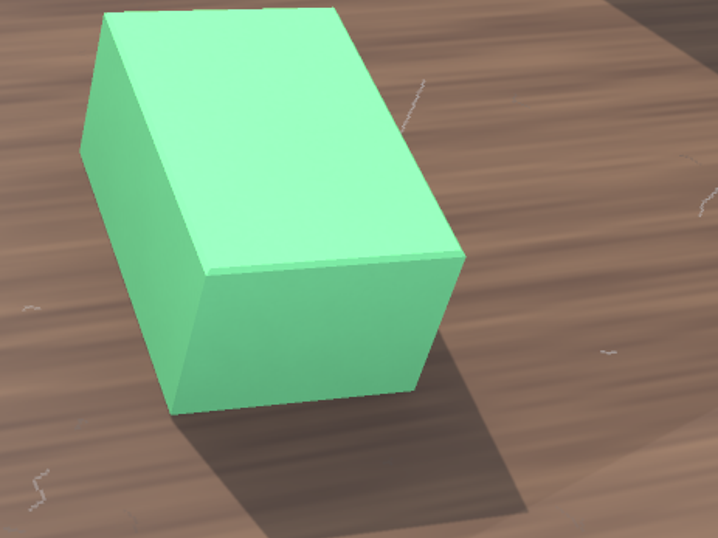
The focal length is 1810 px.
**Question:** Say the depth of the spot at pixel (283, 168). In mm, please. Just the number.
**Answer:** 203

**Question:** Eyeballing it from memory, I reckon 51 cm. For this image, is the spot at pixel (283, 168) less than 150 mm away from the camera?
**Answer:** No.

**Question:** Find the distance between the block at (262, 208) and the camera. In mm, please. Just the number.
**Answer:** 198

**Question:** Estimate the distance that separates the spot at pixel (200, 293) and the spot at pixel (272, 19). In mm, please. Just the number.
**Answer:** 47

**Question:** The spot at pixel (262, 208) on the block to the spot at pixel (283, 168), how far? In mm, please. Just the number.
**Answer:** 8

